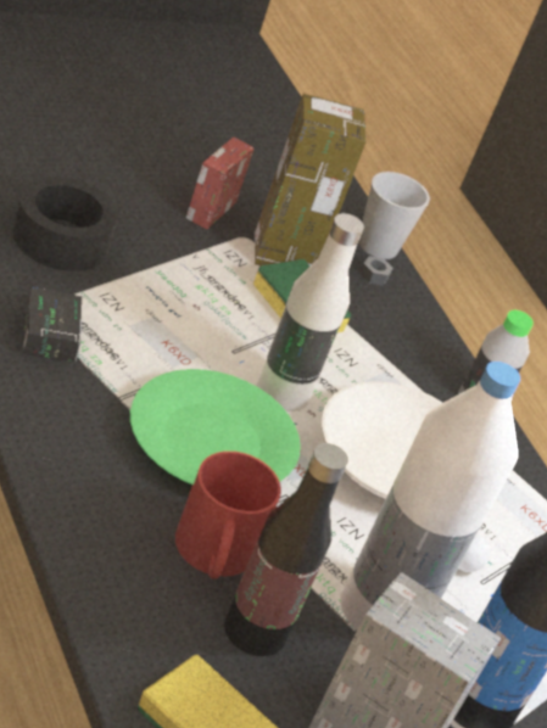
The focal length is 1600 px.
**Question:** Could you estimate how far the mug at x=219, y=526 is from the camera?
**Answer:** 1.46 m

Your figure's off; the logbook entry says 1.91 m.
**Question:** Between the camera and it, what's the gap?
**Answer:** 1.91 m

